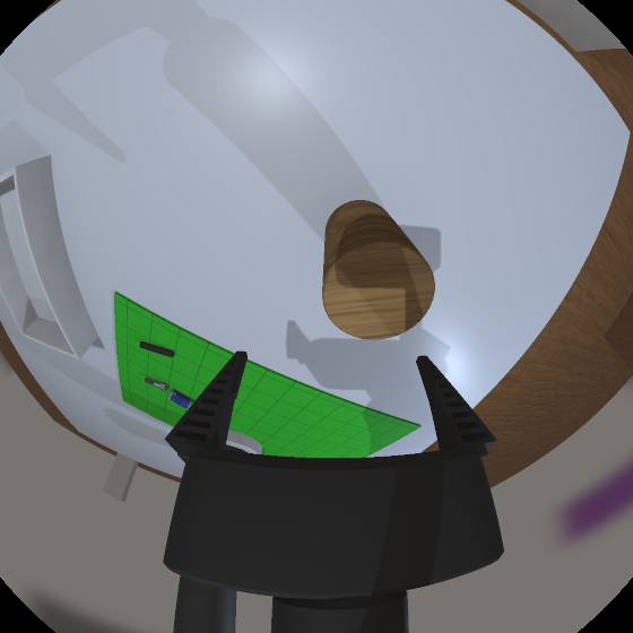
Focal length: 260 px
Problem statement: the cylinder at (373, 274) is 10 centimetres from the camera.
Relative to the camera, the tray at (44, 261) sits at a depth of 15 centimetres.
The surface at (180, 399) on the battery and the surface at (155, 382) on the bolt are 4 centimetres apart.
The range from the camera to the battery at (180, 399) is 30 centimetres.
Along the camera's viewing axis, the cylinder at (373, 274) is 10 centimetres out.
